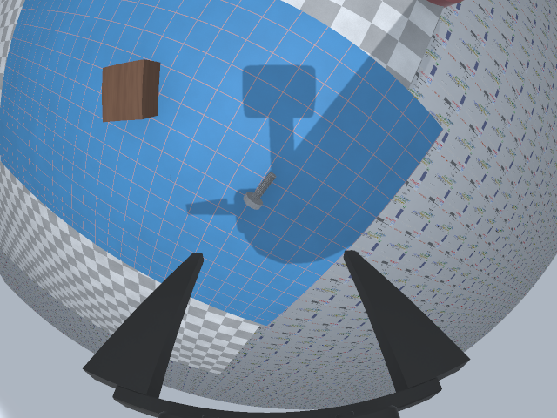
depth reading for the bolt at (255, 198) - 8.1 inches
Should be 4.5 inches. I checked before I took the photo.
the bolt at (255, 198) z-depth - 4.5 inches
